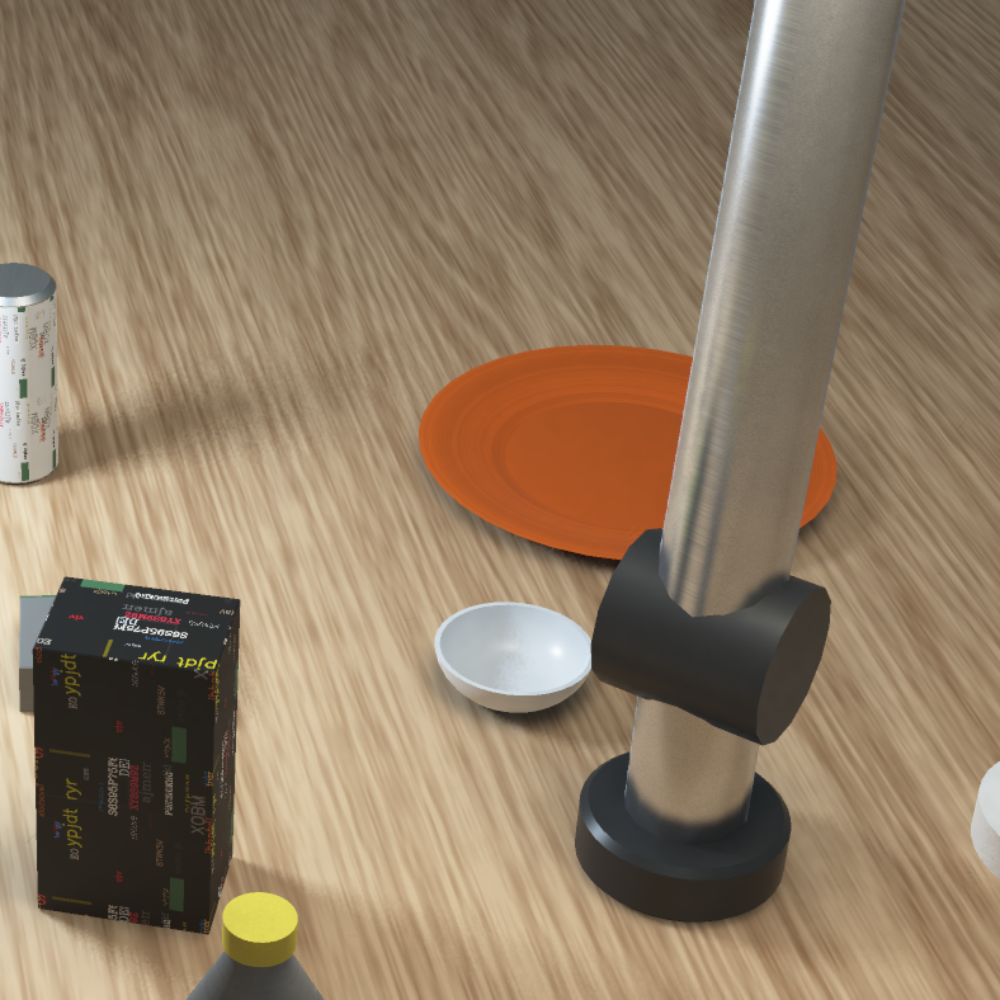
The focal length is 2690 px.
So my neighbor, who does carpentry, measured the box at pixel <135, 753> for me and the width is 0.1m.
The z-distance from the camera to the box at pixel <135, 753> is 1.29m.
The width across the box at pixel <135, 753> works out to 0.1m.
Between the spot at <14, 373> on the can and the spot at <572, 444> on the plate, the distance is 0.37m.
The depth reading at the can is 1.65m.
